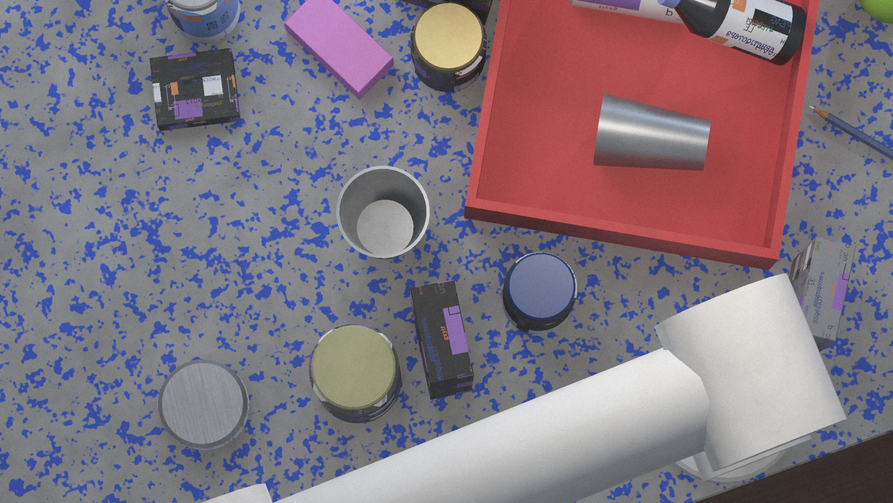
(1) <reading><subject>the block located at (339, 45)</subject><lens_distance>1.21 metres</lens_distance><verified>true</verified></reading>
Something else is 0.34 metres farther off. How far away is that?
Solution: 1.55 metres
